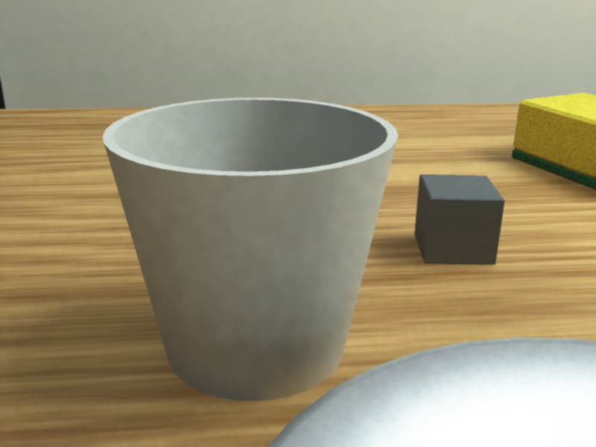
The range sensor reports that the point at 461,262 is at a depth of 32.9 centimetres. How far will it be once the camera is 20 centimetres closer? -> 12.9 centimetres
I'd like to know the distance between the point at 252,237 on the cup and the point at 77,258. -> 17.2 centimetres
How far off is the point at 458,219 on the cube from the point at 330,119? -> 9.6 centimetres
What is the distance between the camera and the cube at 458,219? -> 32 centimetres
